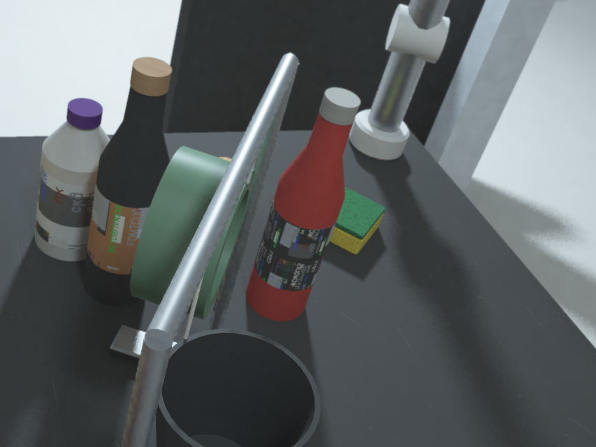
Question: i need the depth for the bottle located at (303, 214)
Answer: about 71.2 centimeters

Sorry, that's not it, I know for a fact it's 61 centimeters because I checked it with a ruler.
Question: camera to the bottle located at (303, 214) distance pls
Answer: 61 centimeters

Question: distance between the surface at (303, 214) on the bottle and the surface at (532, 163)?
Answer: about 164.7 centimeters

